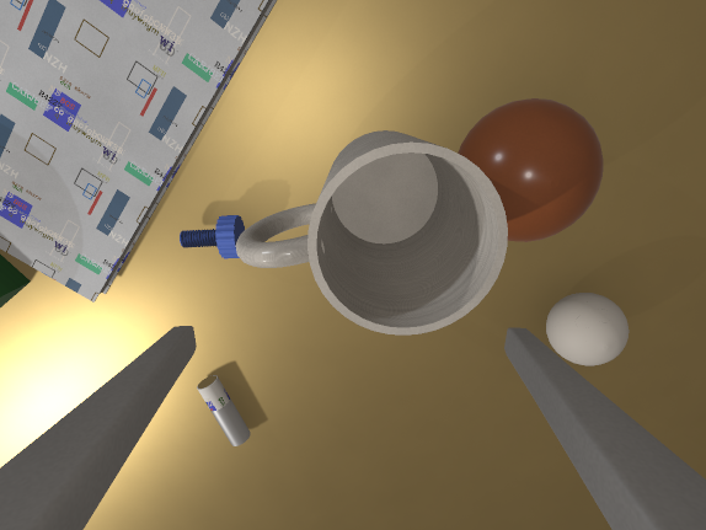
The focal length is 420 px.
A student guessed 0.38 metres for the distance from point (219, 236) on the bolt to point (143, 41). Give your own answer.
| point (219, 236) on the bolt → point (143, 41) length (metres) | 0.1 |
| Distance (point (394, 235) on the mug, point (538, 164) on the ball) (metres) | 0.09 |
